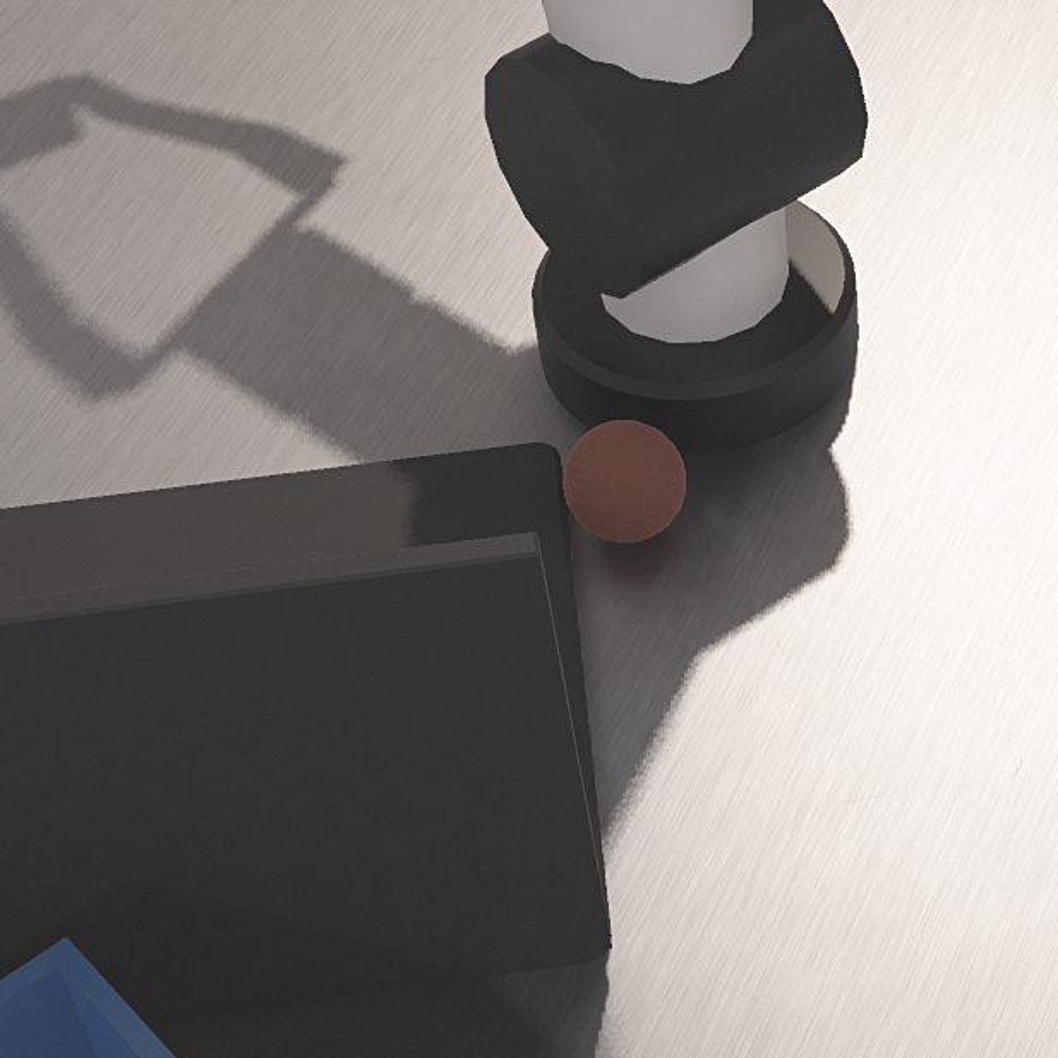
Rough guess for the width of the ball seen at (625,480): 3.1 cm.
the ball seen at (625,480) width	4.2 cm
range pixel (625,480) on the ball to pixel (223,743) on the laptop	24.3 cm
